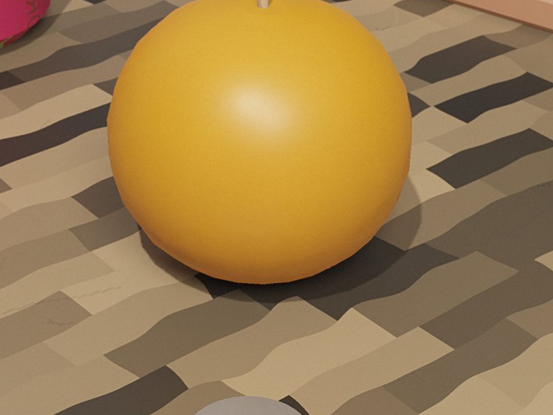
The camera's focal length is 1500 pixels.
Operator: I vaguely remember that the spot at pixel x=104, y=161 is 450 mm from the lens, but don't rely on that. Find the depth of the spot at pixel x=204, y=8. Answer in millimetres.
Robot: The spot at pixel x=204, y=8 sits about 319 mm away.
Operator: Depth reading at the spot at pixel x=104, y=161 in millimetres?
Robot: The depth is 384 mm.
